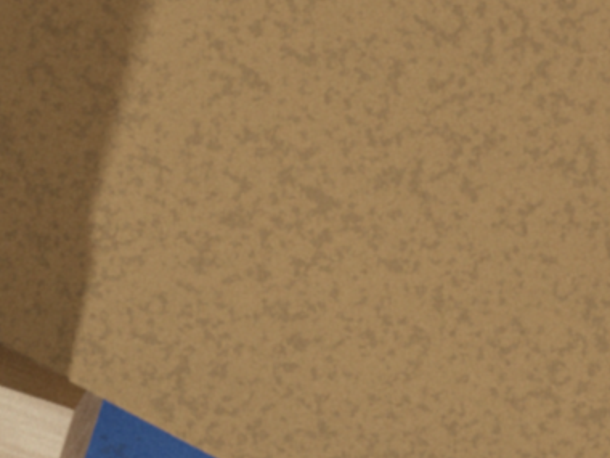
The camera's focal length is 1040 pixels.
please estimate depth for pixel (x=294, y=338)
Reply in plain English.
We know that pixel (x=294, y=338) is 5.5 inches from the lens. Seen from the camera, pixel (x=294, y=338) lies at a depth of 5.5 inches.
